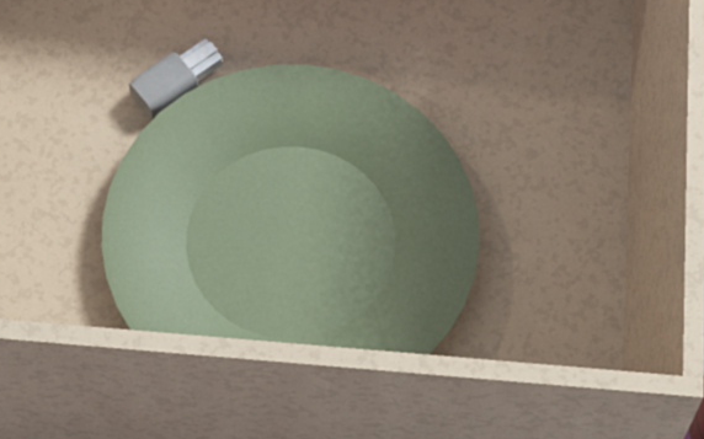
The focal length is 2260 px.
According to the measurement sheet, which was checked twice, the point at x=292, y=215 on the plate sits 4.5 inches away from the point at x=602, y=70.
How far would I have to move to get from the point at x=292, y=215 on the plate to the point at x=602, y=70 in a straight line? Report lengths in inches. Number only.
4.5

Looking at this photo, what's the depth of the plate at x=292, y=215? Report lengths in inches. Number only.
28

